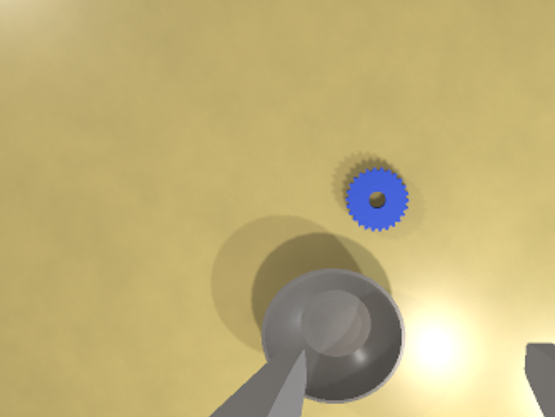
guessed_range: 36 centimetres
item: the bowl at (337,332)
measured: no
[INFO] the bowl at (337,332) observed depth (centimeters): 40.4
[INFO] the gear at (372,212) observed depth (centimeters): 38
